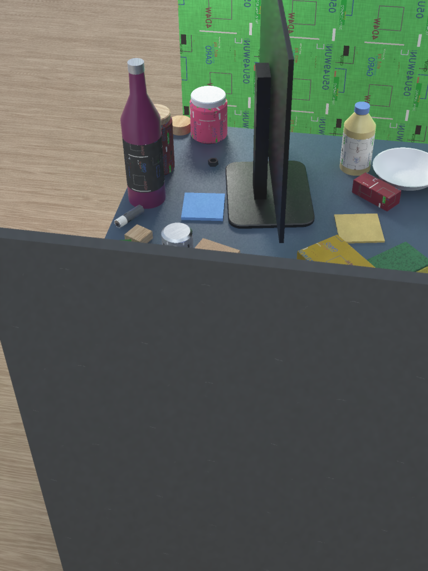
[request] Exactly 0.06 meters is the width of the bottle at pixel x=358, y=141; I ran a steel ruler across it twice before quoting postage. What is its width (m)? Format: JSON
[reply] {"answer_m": 0.06}
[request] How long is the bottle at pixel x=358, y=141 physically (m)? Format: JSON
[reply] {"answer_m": 0.15}
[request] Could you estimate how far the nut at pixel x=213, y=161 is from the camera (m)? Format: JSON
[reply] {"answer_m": 1.71}
